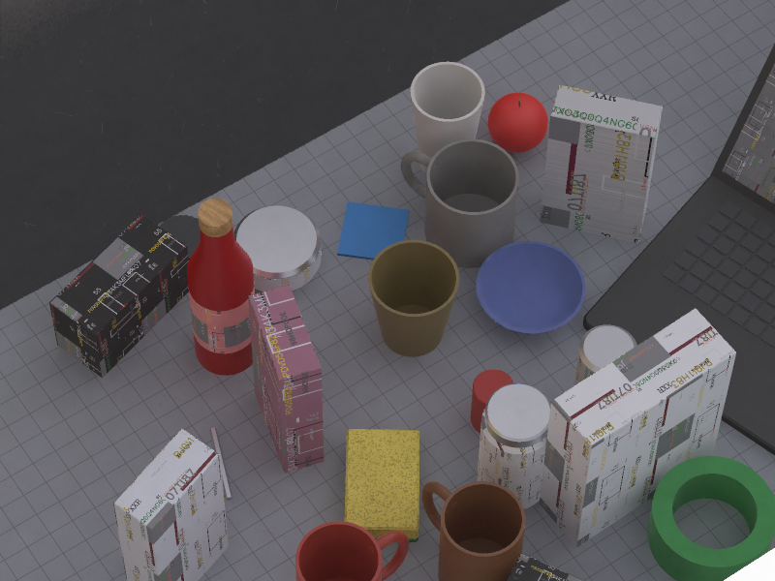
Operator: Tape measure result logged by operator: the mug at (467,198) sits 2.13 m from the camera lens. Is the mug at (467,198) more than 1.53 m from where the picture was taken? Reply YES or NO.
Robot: YES.
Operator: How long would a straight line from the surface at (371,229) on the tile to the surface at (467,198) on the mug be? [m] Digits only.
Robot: 0.08
